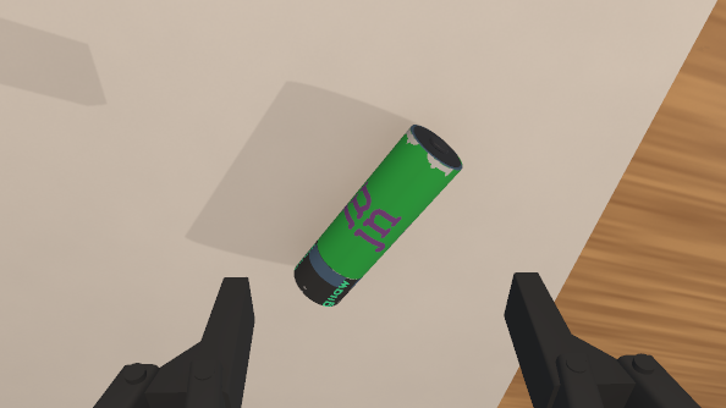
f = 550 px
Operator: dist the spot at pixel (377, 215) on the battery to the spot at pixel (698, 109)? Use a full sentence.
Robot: The 3D distance between the spot at pixel (377, 215) on the battery and the spot at pixel (698, 109) comes to 0.115m.
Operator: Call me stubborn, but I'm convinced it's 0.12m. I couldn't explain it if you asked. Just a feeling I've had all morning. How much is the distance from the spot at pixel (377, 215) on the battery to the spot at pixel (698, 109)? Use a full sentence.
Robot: Measured point to point, the spot at pixel (377, 215) on the battery and the spot at pixel (698, 109) are 0.115m apart.
